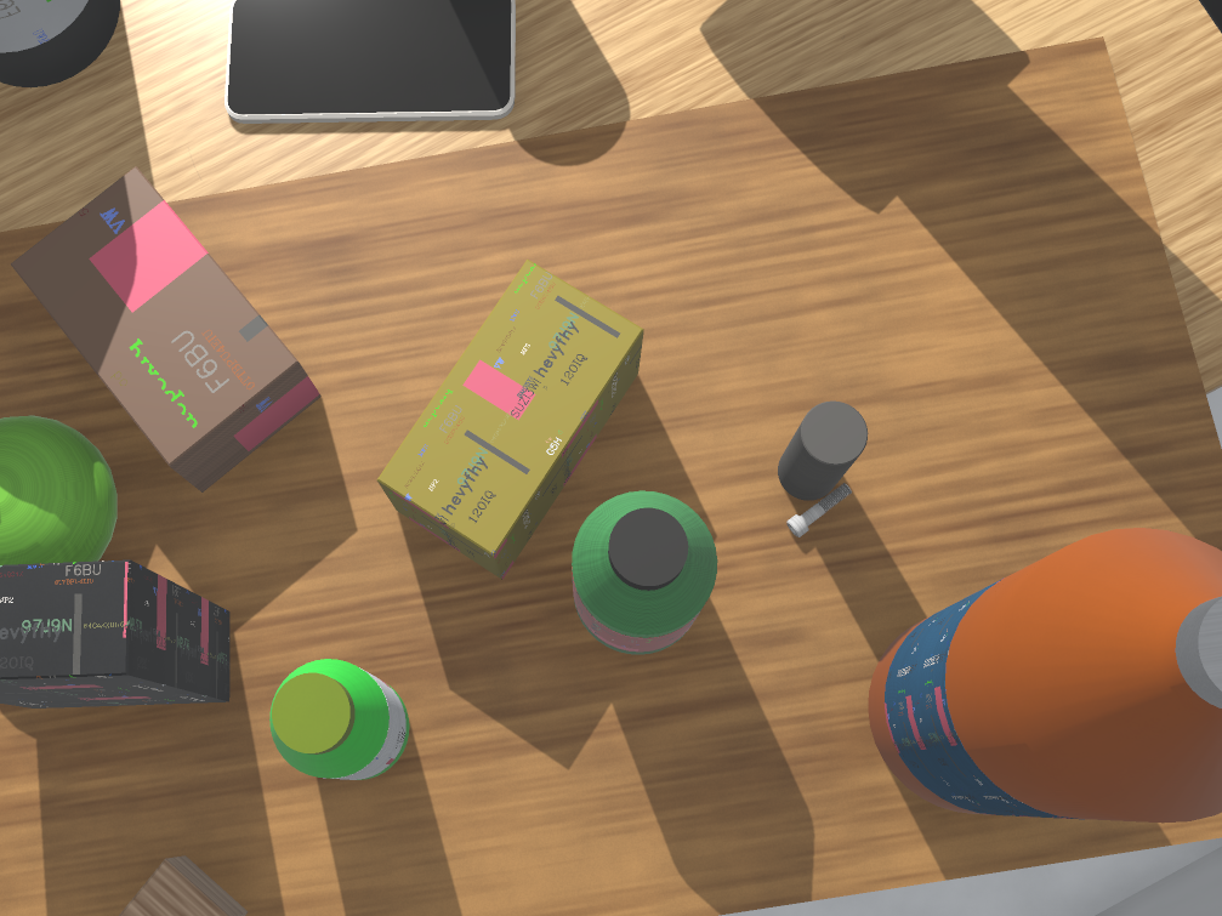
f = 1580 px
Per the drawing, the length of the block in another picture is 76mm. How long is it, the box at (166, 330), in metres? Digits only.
0.136

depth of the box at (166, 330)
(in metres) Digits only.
0.708

